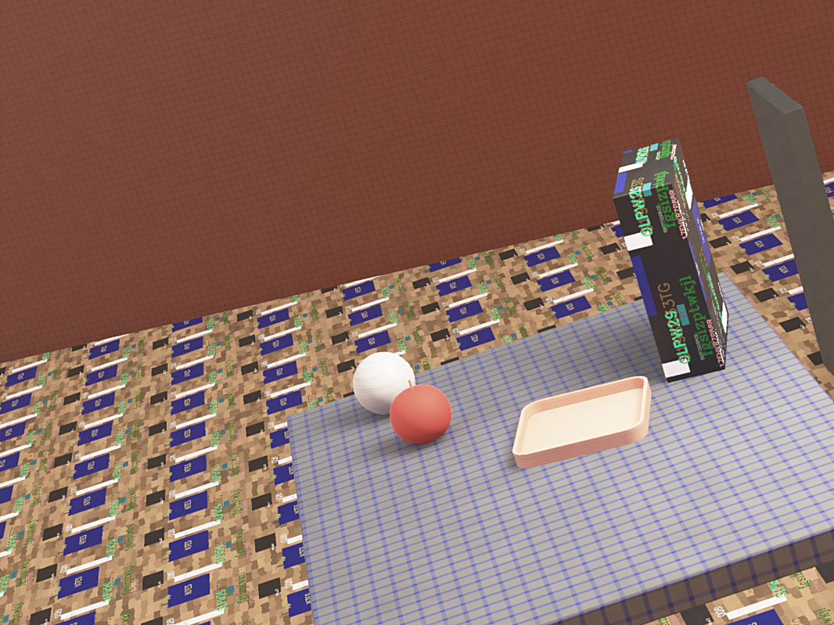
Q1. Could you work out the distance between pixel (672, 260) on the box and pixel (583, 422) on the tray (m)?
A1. 0.18 m

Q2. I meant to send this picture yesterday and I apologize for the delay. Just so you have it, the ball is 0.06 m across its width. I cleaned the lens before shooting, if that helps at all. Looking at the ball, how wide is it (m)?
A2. 0.06 m

